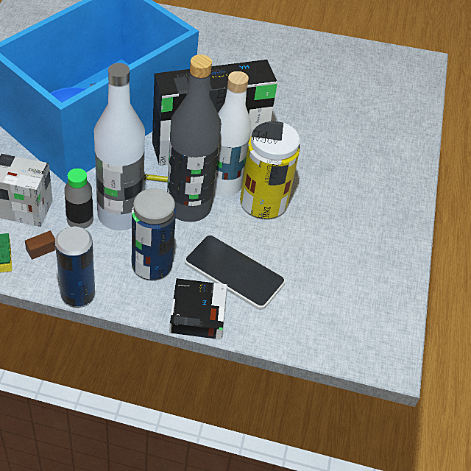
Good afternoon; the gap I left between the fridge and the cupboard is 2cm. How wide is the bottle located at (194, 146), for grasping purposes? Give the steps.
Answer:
Distance from the camera ≈ 124.9 cm
Opposite edges: (170, 136), (218, 140)
Size in the image = √((218 − 170)² + (140 − 136)²) = 48 px
Focal length ≈ 840 px
Physical size = distance from the camera × size in the image ÷ focal length = 124.9 × 48 ÷ 840 = 7.1 cm
